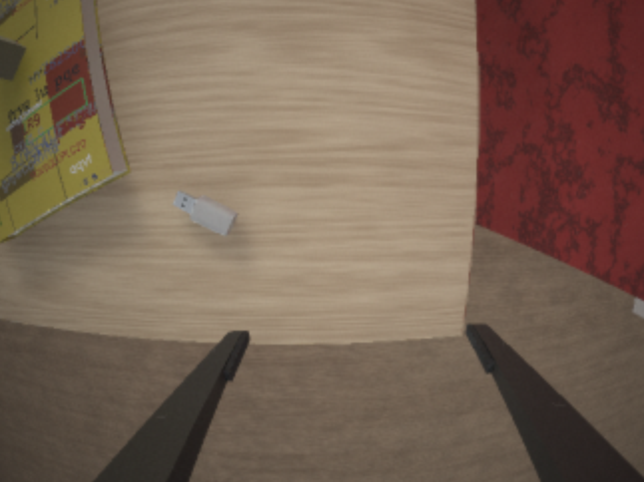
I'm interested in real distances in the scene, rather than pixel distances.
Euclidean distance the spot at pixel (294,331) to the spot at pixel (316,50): 6 inches
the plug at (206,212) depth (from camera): 7 inches
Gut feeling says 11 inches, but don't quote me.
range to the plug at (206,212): 7 inches
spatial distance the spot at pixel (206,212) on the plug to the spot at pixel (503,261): 36 inches
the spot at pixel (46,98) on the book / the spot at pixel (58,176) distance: 2 inches
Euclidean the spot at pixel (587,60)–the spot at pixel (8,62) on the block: 21 inches
